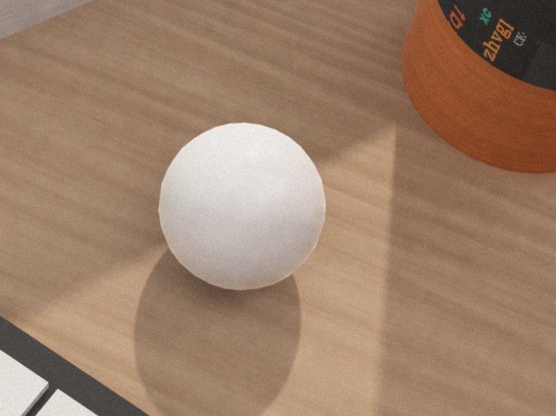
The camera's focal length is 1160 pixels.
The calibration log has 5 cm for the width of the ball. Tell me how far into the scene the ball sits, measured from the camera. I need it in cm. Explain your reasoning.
True size ≈ 5.0 cm (as stated)
Edge pixels: (159, 206), (325, 206)
Apparent size = 325 − 159 = 166 px
Distance from the camera = focal length × true size / apparent size = 1160 × 5.0 / 166 = 34.9 cm
